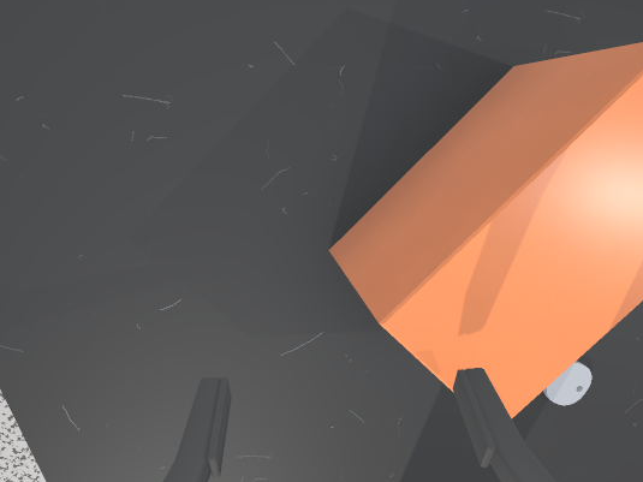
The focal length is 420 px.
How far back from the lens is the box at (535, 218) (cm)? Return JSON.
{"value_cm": 12.5}
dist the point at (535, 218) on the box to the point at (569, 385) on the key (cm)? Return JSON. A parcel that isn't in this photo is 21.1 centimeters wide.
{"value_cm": 16.5}
